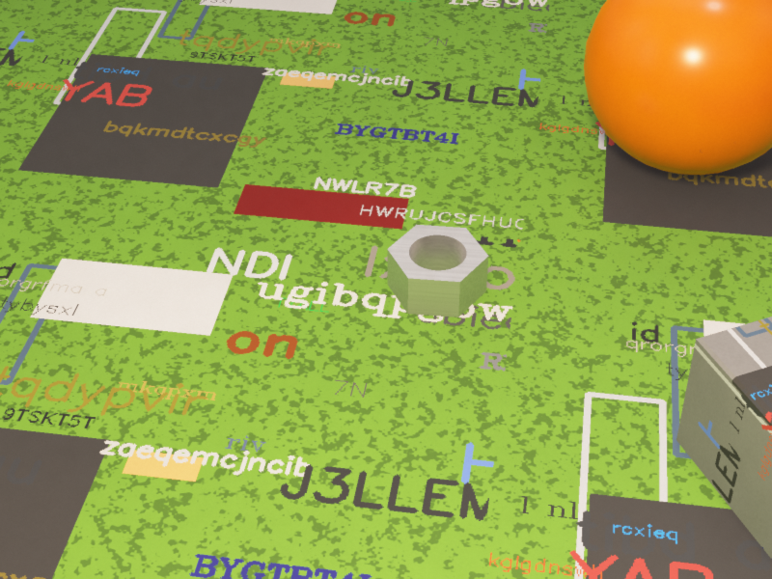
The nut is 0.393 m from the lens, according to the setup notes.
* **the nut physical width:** 0.029 m.
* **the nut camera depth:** 0.393 m.
